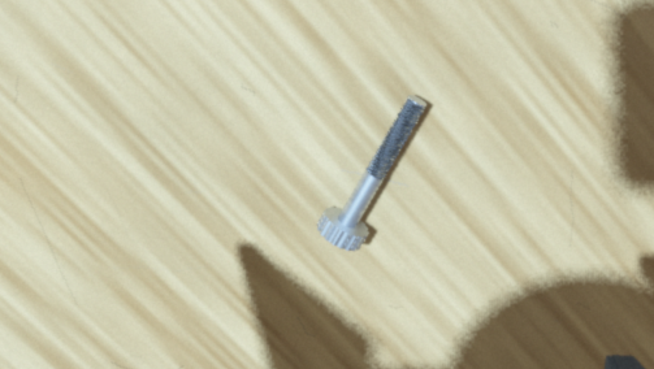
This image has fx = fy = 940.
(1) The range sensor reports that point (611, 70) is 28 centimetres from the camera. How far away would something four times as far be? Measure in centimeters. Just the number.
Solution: 112
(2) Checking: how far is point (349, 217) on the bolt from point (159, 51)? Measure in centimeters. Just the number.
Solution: 7.7
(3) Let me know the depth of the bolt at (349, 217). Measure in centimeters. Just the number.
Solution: 29.2
